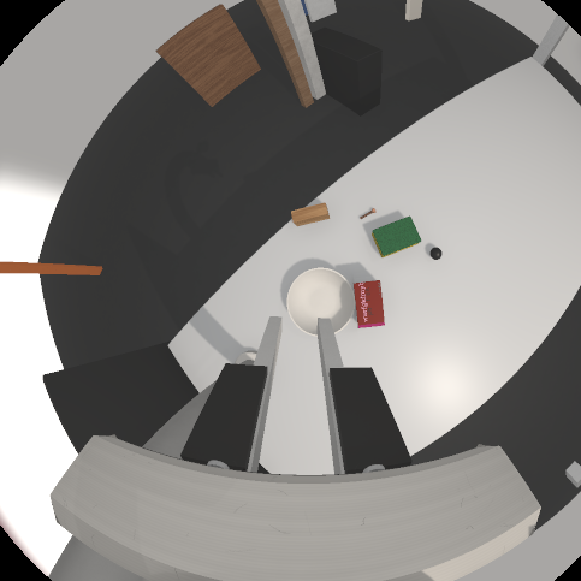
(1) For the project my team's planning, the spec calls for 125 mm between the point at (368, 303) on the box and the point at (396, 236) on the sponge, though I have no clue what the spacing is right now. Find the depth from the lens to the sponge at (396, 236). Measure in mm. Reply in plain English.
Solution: The sponge at (396, 236) has a depth from the camera of 417 mm.
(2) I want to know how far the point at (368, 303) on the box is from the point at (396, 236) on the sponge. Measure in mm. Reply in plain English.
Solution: The distance from the point at (368, 303) on the box to the point at (396, 236) on the sponge is 145 mm.
